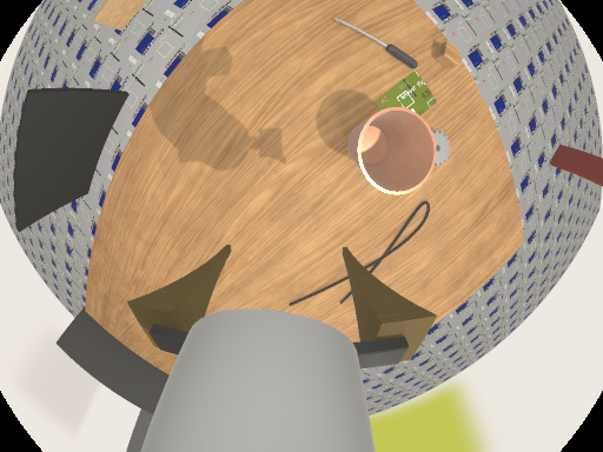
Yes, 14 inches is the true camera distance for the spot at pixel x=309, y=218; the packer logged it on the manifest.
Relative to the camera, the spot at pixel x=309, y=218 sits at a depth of 14 inches.
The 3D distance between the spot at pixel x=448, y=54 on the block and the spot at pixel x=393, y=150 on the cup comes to 8 inches.
